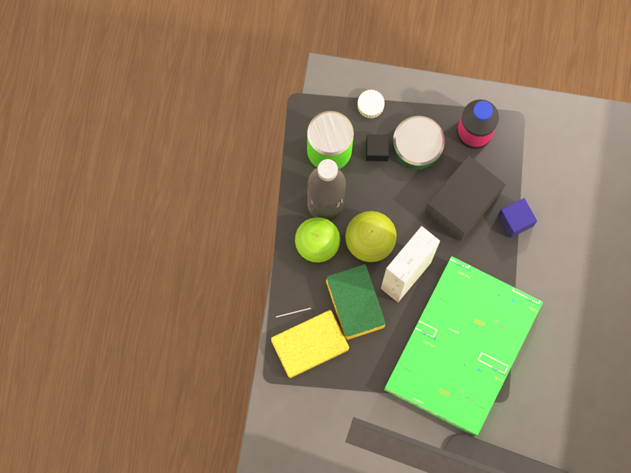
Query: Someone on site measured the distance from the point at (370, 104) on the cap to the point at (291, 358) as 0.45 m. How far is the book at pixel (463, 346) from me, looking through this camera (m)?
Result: around 2.57 m
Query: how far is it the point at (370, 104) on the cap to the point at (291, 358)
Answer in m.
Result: 0.45 m
